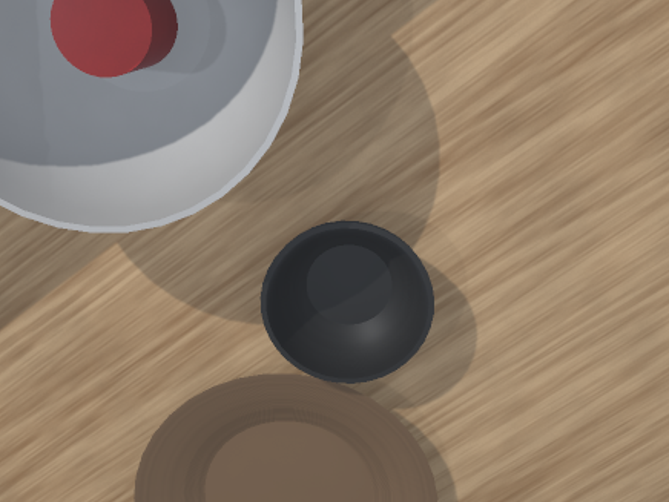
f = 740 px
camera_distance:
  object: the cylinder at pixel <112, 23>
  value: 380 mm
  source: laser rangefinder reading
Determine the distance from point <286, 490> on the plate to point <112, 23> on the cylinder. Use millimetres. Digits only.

333

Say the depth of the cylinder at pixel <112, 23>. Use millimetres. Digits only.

380

